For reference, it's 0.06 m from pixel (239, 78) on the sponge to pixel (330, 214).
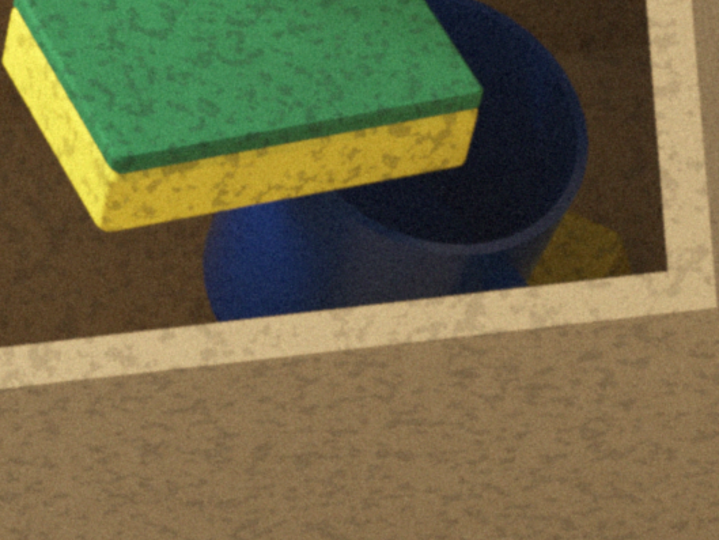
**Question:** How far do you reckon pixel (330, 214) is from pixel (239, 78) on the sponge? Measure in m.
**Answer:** 0.06

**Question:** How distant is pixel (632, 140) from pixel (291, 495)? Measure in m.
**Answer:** 0.24

